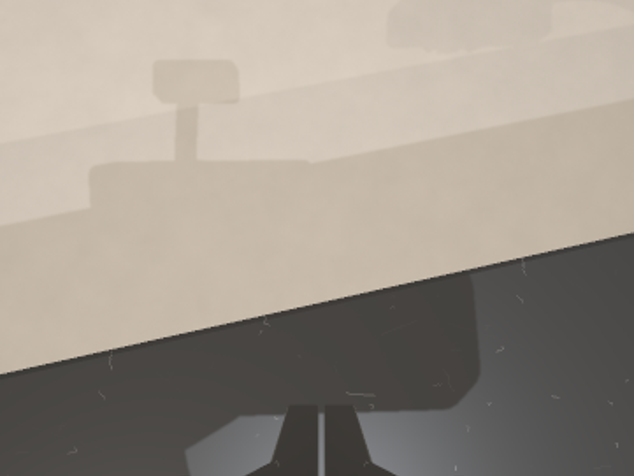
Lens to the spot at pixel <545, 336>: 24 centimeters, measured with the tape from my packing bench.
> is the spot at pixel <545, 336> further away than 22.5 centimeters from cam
Yes.
